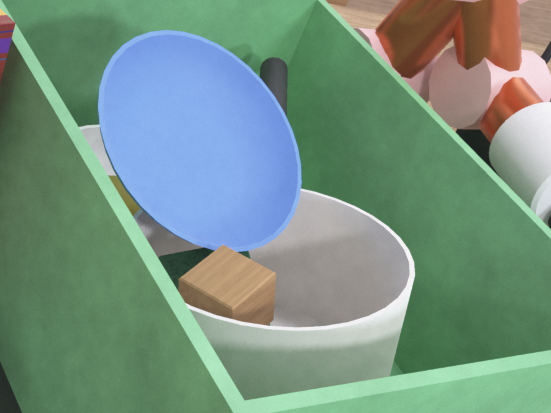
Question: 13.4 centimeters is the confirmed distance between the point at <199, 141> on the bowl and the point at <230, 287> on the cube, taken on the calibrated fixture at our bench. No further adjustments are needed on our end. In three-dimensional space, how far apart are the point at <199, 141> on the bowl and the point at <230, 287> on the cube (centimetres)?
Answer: 13.4 centimeters

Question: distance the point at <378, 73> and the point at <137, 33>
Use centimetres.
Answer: 18.3 centimeters

